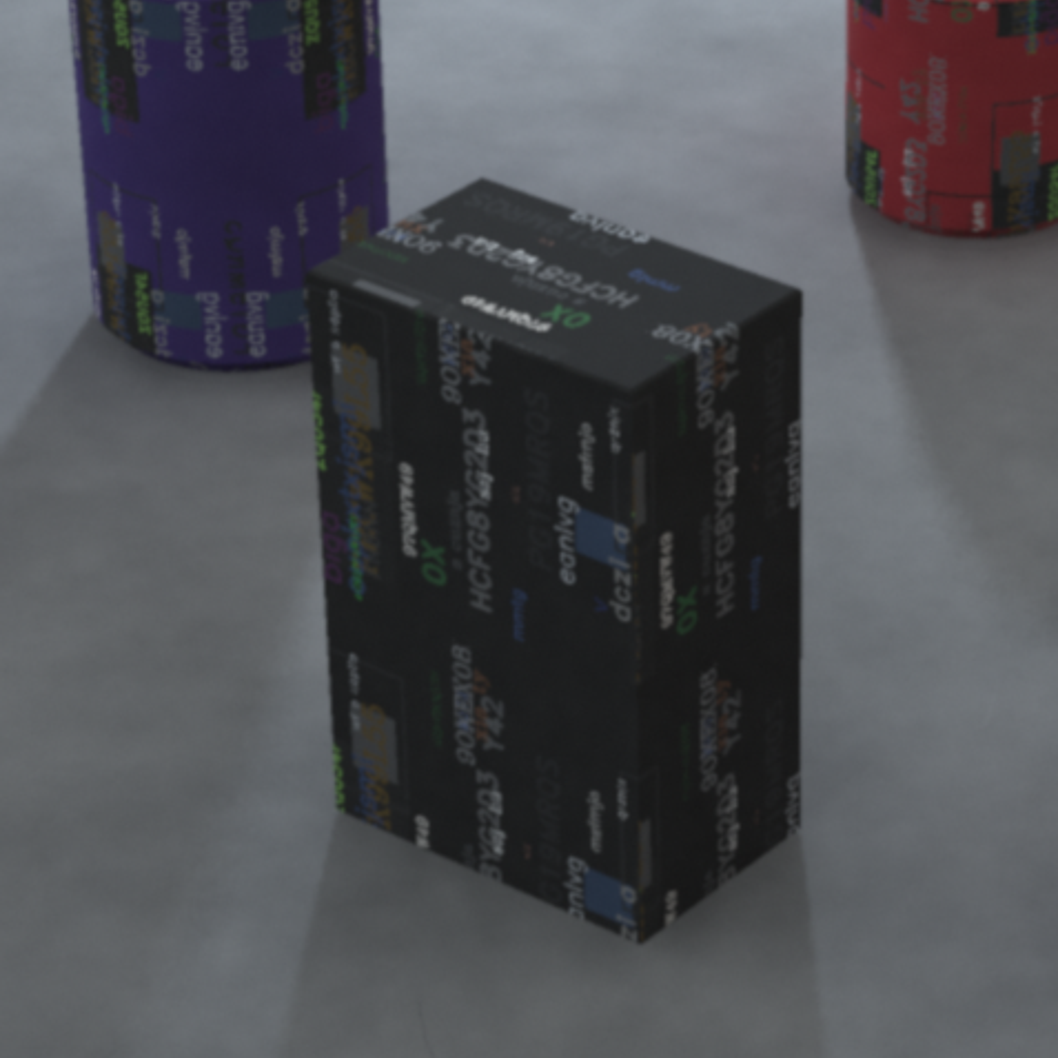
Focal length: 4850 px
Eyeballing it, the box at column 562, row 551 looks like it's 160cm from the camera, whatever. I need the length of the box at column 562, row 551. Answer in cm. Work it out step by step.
Distance ≈ 117.1 cm
Edge pixels: (554, 205), (554, 906)
Size in pixels = 906 - 205 = 701 px
Real size = distance * size in pixels / focal length = 117.1 * 701 / 4850 = 16.9 cm
